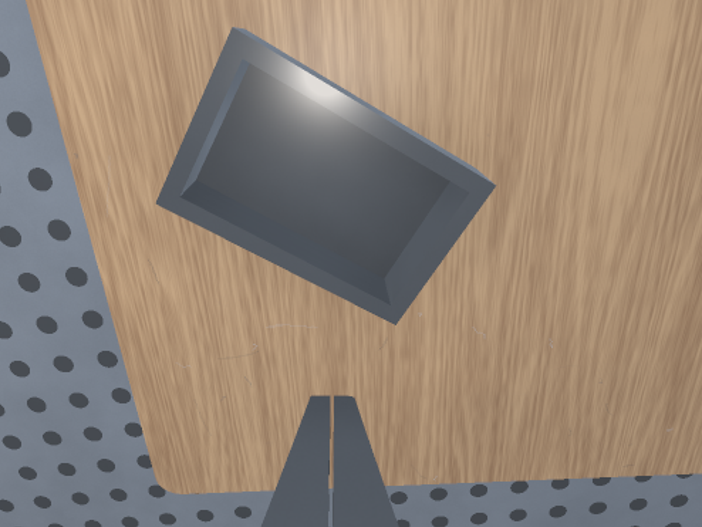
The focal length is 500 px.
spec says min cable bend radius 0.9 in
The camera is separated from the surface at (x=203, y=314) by 9.9 in.
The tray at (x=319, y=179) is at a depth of 8.8 in.
